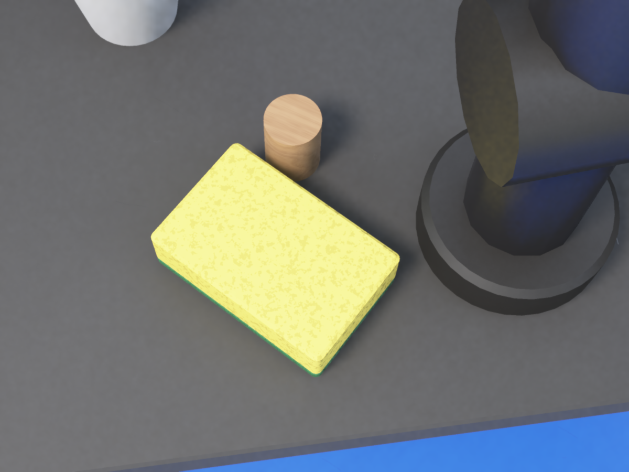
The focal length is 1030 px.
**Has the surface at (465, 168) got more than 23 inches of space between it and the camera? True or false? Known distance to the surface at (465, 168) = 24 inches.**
True.

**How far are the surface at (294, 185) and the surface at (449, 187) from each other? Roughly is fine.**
4 inches.

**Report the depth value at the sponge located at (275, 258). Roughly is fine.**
23 inches.

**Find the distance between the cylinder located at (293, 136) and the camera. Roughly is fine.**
24 inches.

